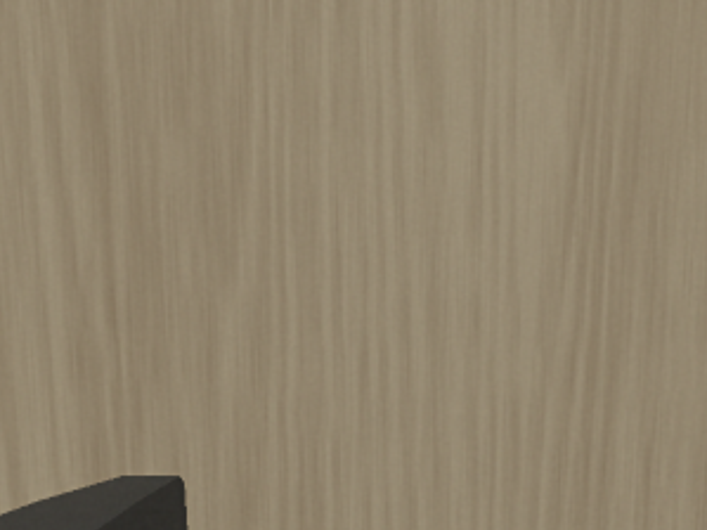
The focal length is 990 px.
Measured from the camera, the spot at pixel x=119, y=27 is 15.9 centimeters away.
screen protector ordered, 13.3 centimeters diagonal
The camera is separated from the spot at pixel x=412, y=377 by 16 centimeters.
